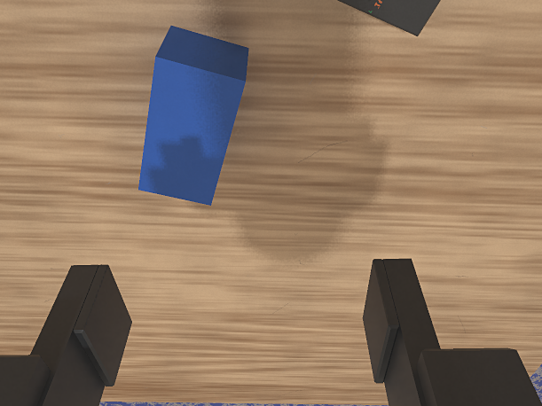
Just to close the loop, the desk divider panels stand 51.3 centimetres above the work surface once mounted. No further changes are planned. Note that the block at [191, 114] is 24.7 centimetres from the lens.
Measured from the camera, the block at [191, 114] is 24.7 centimetres away.
